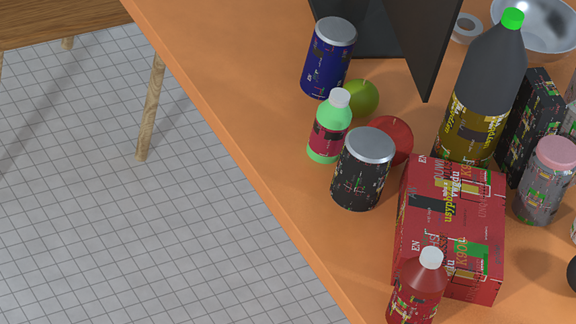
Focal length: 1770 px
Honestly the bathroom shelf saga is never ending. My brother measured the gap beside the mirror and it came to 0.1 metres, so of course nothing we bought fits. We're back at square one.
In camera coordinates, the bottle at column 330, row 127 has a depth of 2.6 metres.
